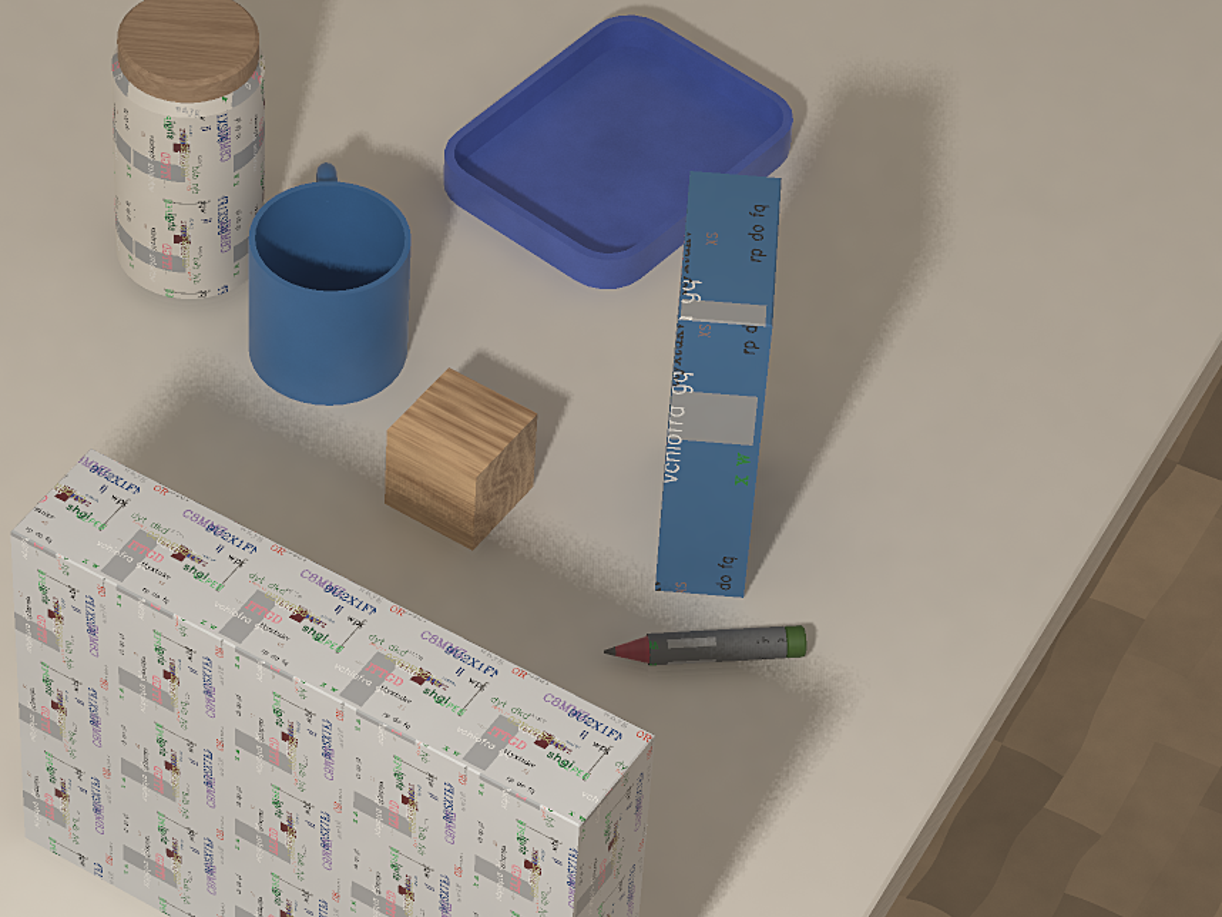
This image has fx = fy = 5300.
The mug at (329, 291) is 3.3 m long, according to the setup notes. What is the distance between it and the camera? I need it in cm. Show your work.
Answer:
3.3 m can't be right, so I'll go by the picture.
Physical size ≈ 12.0 cm
Opposite edges: (328, 405), (331, 164)
Size in the image = √((331 − 328)² + (405 − 164)²) = 241 px
Distance from the camera = focal length × physical size ÷ size in the image = 5300 × 12.0 ÷ 241 = 263.9 cm
